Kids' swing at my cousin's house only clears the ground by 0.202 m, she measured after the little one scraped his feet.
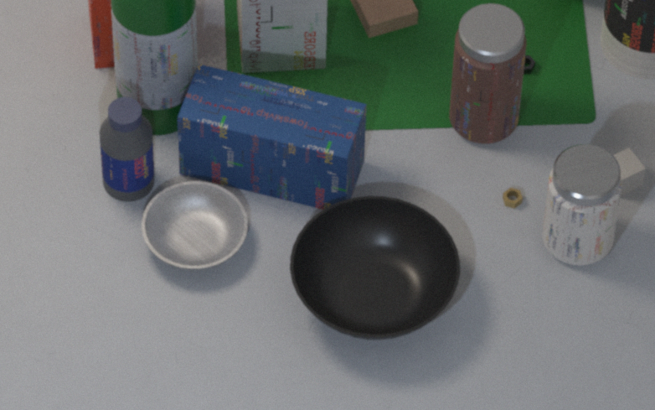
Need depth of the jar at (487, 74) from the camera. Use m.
approx. 2.99 m
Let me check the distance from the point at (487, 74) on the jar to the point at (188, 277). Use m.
approx. 0.33 m
